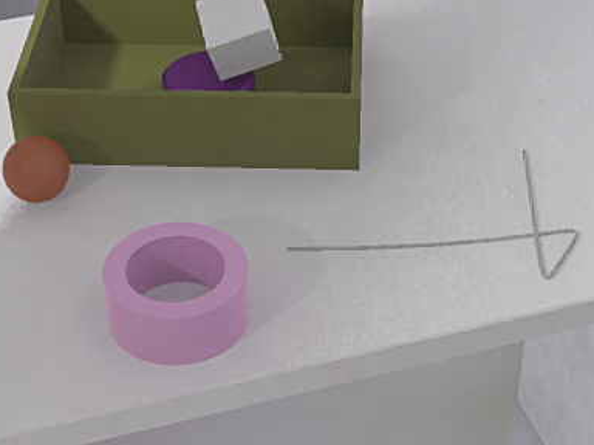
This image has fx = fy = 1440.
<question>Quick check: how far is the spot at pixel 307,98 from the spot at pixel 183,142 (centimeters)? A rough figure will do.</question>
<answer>~12 centimetres</answer>
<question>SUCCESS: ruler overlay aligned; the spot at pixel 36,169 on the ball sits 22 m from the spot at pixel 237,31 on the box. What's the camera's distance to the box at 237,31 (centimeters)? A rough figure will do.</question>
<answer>~126 centimetres</answer>
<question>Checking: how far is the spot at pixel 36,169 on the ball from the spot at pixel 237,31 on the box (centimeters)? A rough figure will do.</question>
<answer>About 22 centimetres, going by the photo. Is 22 m a typo?</answer>
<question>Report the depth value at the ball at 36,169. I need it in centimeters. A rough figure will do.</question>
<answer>~118 centimetres</answer>
